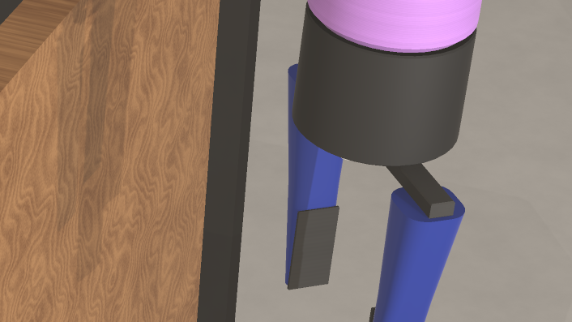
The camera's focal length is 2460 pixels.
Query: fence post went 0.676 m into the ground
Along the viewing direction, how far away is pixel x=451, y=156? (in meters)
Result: 2.996 m
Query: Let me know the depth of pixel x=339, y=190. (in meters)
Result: 2.908 m
